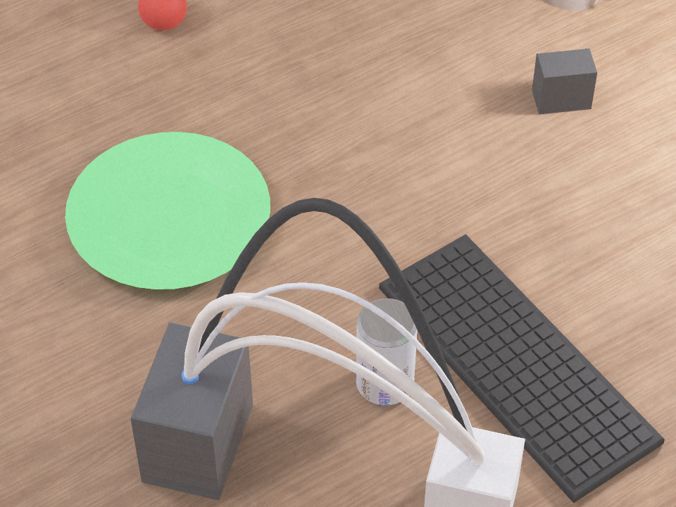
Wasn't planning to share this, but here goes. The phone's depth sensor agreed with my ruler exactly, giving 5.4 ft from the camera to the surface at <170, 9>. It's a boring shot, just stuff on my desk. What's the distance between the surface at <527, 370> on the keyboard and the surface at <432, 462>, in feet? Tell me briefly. 0.5 ft
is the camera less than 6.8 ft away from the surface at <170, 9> Yep
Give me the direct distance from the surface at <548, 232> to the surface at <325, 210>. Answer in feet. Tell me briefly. 1.3 ft
